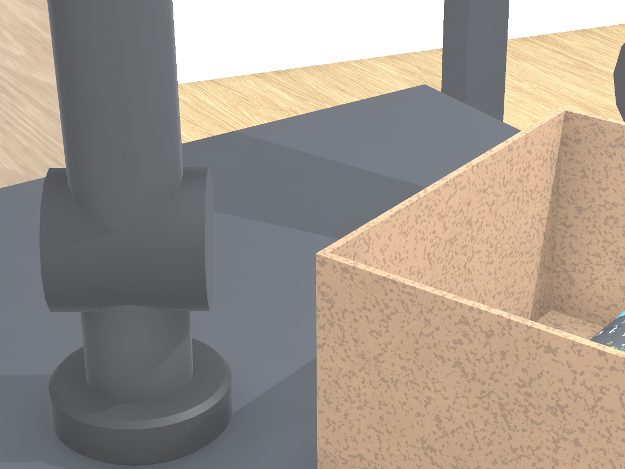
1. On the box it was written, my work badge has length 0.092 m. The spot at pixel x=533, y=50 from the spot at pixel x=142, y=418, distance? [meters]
2.908 m.
